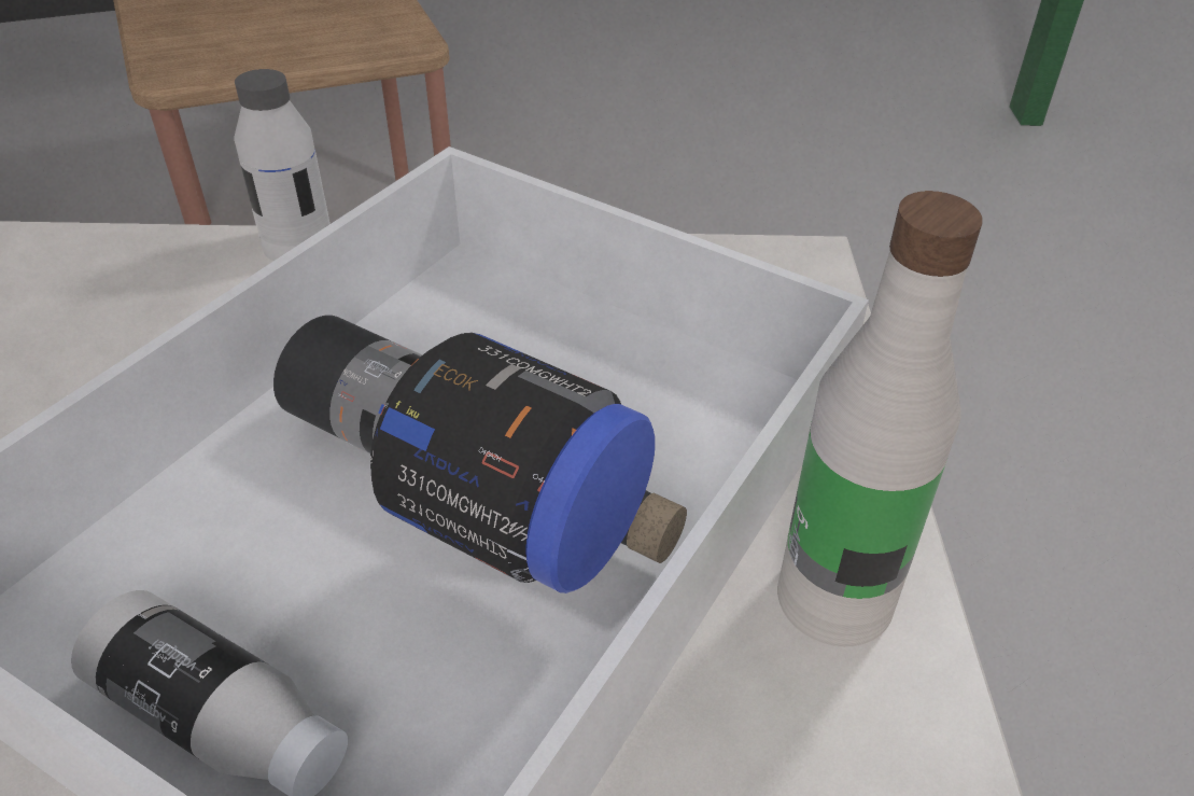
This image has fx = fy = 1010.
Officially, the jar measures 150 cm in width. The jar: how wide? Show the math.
150 cm can't be right, so I'll go by the picture.
Distance ≈ 42.2 cm
Edges: (464, 552), (556, 368)
Size in pixels = √((556 − 464)² + (552 − 368)²) = 206 px
Actual size = distance × size in pixels ÷ focal length = 42.2 × 206 ÷ 1010 = 8.6 cm
